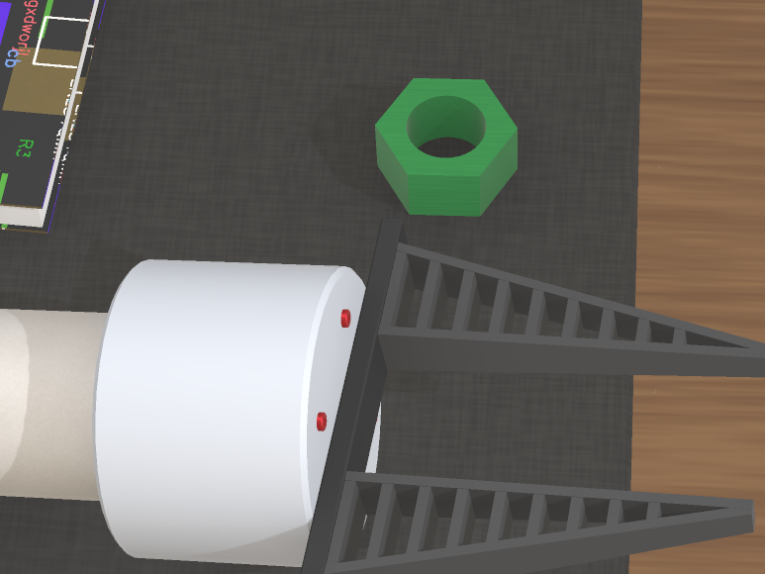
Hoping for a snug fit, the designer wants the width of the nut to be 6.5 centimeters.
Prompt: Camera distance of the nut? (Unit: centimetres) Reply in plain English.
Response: That's 88 centimeters.

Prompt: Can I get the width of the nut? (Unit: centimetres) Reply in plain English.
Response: Around 4.4 centimeters, I'd say.

